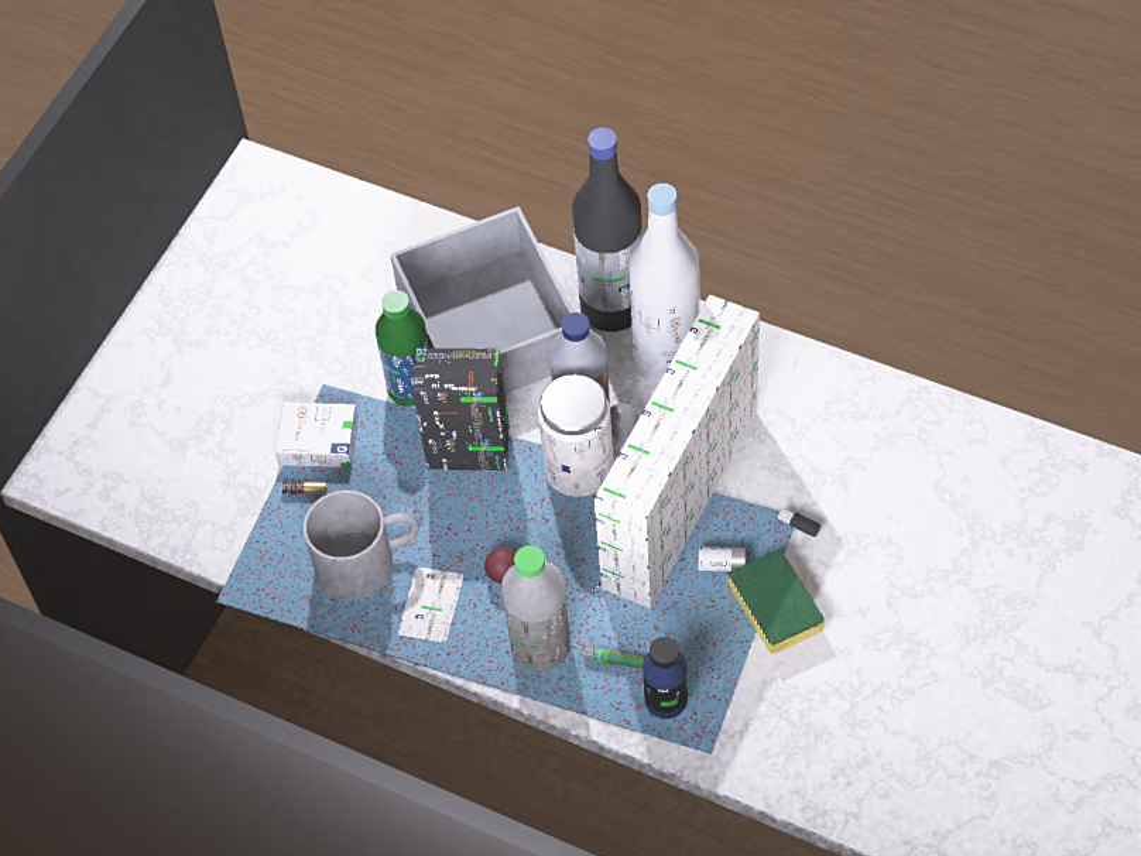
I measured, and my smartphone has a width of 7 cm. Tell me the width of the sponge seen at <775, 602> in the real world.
7 cm
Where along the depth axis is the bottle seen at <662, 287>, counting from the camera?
259 cm
